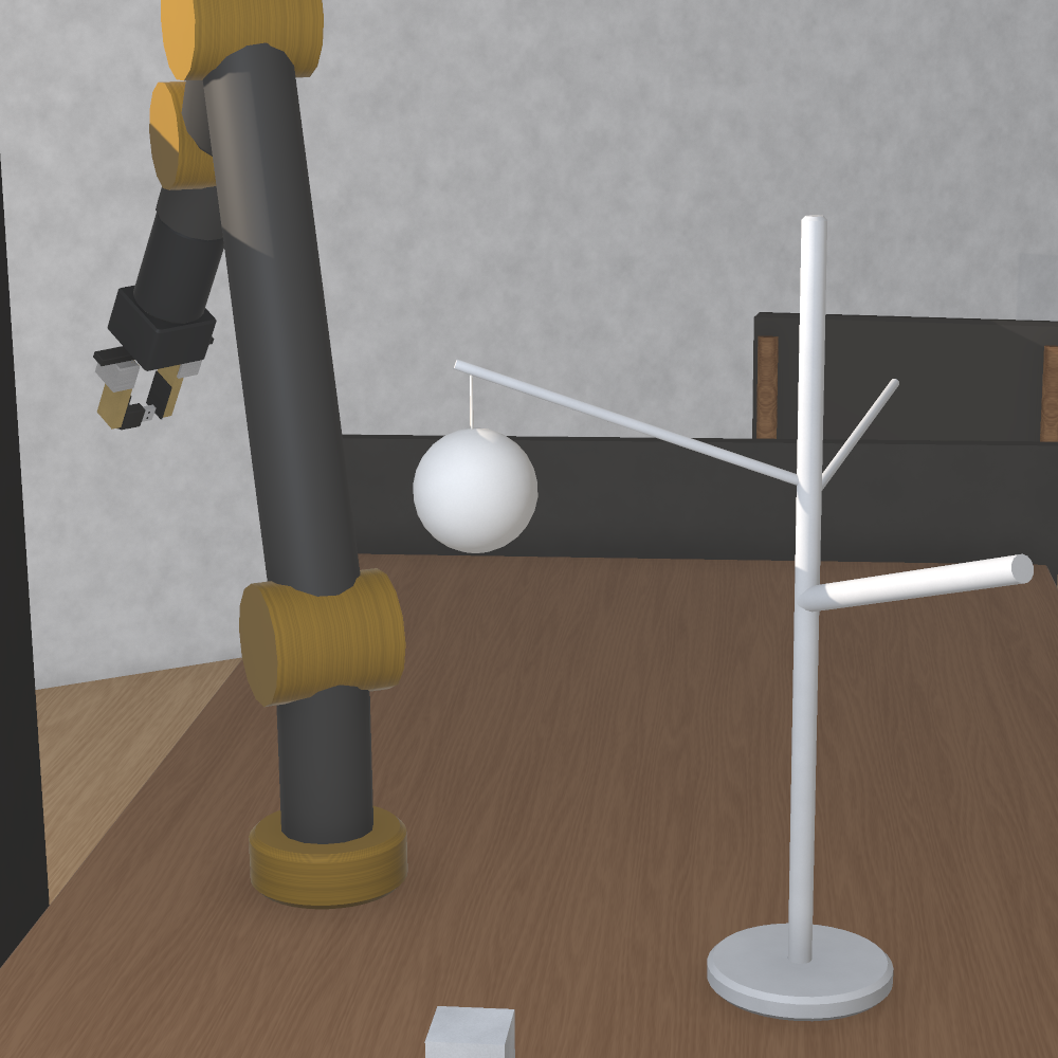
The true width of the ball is 6.3 centimeters.
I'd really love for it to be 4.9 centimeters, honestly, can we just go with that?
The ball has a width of 6.3 centimeters.
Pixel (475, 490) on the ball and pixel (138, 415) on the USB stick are 62.9 centimeters apart.
